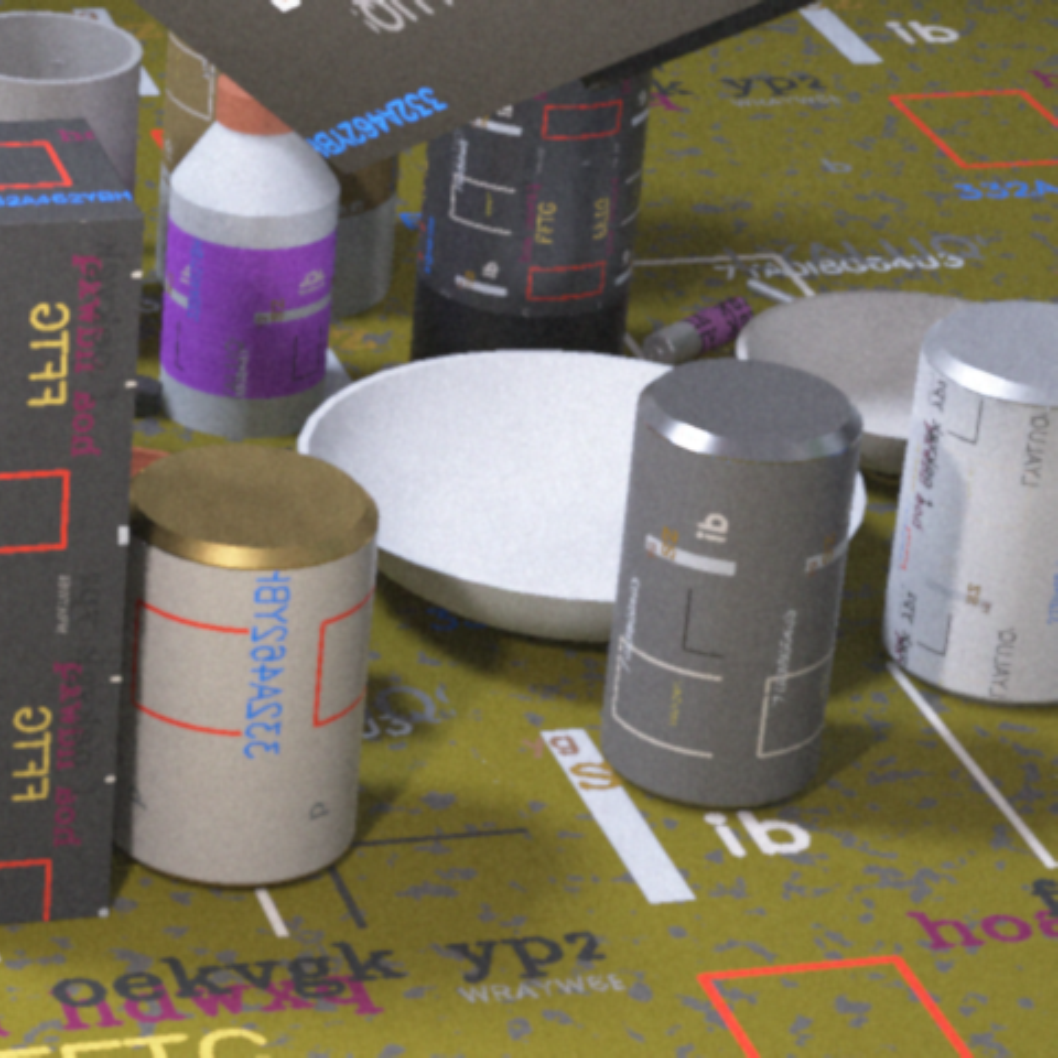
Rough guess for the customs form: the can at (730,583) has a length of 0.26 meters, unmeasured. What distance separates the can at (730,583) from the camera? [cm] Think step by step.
True span ≈ 13.4 cm
Edges: (697, 807), (757, 359)
Span in pixels = √((757 − 697)² + (807 − 359)²) = 452 px
Focal length ≈ 4500 px
Distance from the camera = focal length × true span ÷ span in pixels = 4500 × 13.4 ÷ 452 = 133.4 cm
